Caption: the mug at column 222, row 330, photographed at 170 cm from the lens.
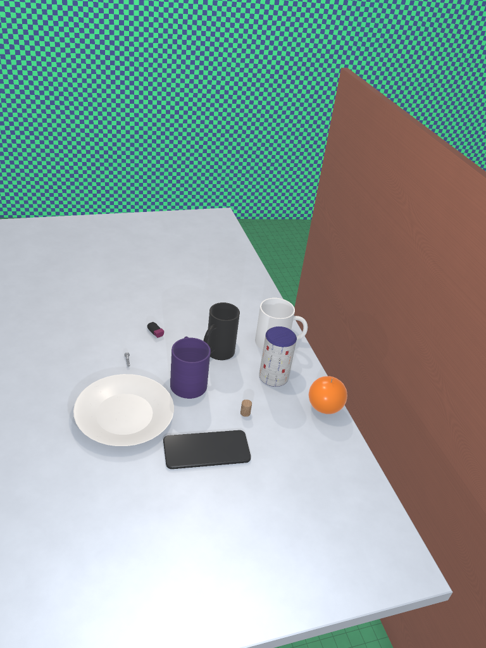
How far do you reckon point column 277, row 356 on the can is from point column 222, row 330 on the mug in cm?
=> 17.7 cm.
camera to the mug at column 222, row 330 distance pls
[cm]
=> 170 cm.
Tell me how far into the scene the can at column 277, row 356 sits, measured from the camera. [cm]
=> 163.1 cm.
